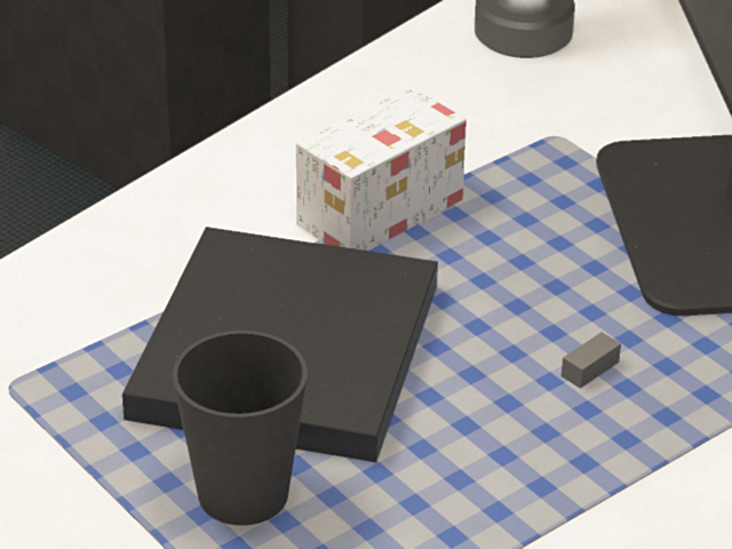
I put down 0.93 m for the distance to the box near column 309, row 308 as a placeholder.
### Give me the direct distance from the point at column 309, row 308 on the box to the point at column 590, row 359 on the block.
around 0.2 m

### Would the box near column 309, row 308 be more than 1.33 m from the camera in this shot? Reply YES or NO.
YES

